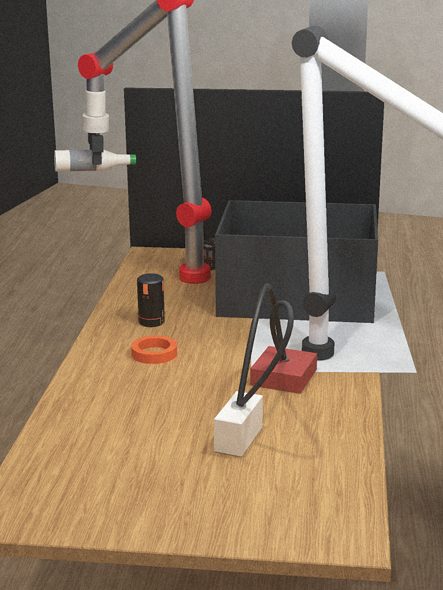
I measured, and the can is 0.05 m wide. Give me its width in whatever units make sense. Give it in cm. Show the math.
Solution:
Real size ≈ 5.0 cm, as given
Answer: 5.0 cm
